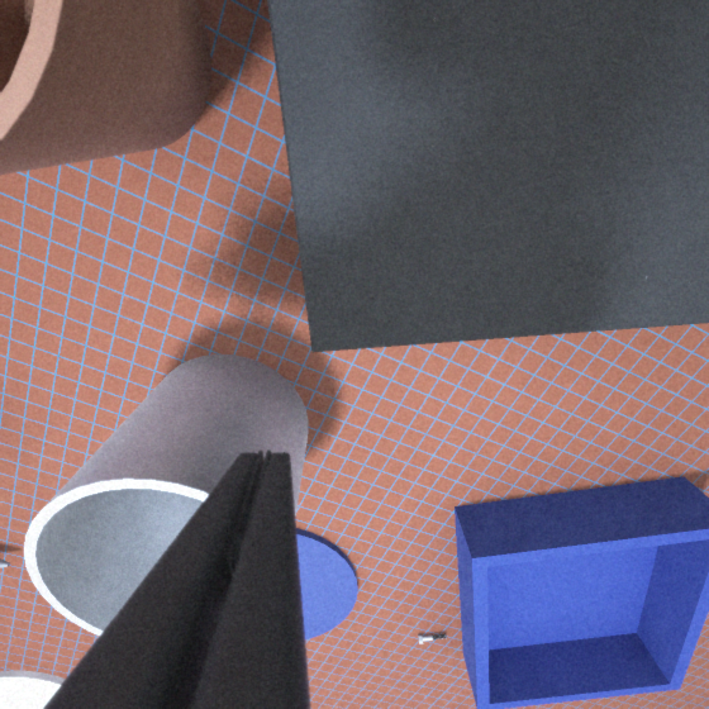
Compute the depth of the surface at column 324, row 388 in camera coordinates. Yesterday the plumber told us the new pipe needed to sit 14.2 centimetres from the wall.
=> 17.7 centimetres
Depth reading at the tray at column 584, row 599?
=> 24.1 centimetres
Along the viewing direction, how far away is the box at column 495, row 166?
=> 10.5 centimetres
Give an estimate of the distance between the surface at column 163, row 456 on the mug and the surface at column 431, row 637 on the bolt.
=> 24.2 centimetres
